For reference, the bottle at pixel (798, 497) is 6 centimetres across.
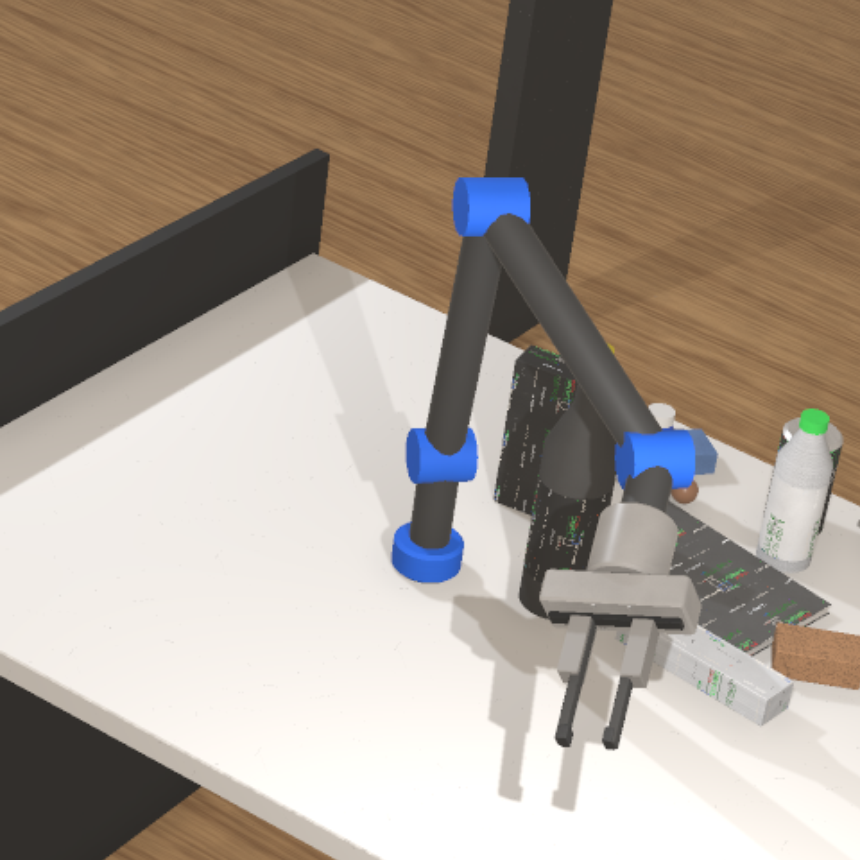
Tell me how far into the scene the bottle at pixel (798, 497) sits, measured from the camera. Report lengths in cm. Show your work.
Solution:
Real span ≈ 6.0 cm (your figure)
Edges: (771, 484), (825, 496)
Apparent span = √((825 - 771)² + (496 - 484)²) = 55 px
Focal length ≈ 2960 px
Distance from the camera = focal length · real span / apparent span = 2960 · 6.0 / 55 = 322.9 cm
